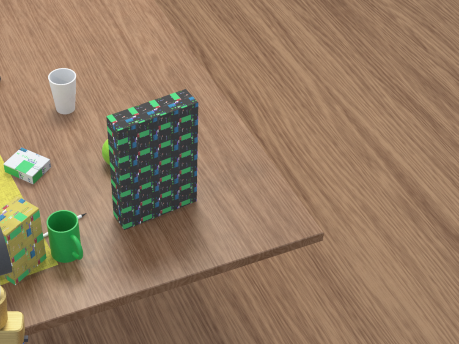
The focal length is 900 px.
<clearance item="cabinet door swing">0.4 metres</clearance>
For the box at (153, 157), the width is 0.21 metres.
